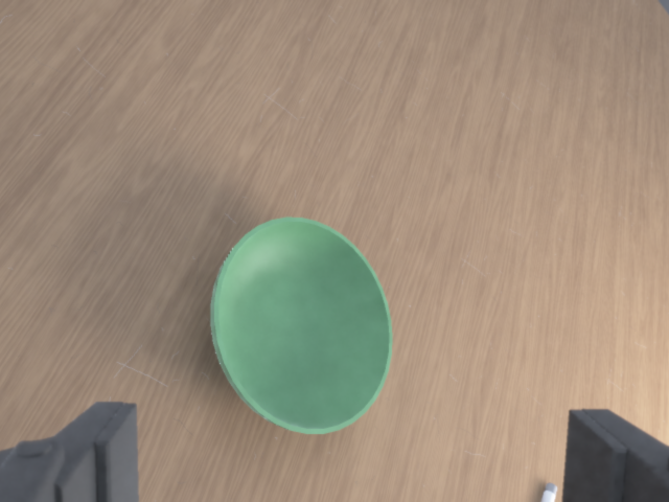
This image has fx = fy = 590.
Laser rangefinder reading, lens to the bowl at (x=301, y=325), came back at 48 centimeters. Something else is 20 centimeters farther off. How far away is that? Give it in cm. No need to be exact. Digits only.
68
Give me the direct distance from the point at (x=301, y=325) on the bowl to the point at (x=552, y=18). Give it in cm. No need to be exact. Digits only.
72
